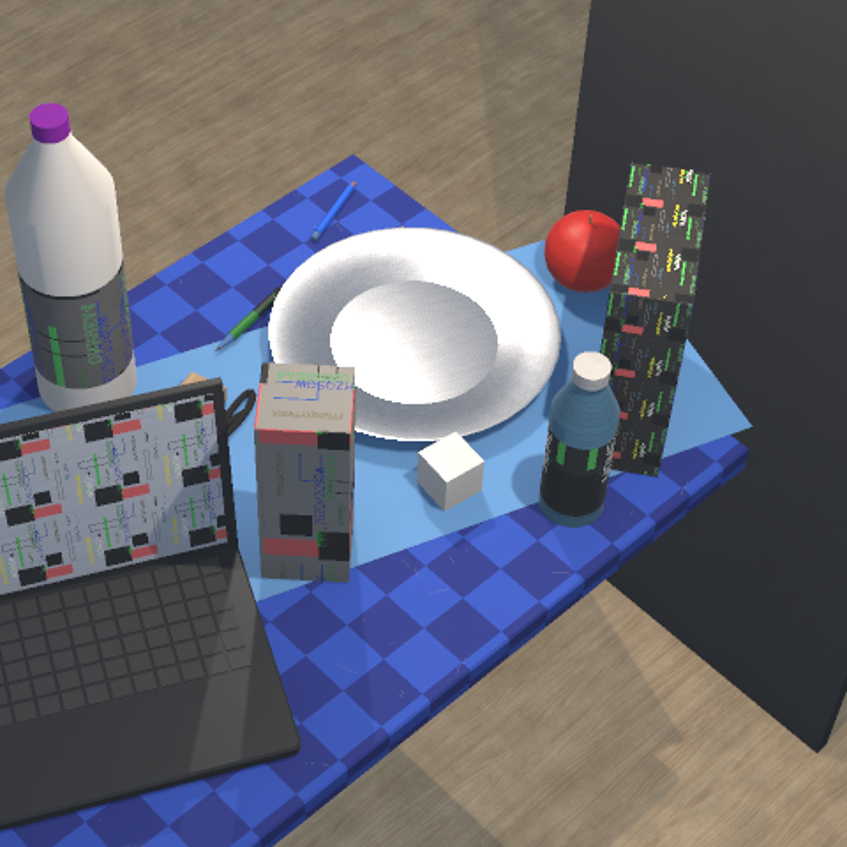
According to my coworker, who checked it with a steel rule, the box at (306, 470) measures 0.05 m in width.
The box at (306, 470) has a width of 0.05 m.
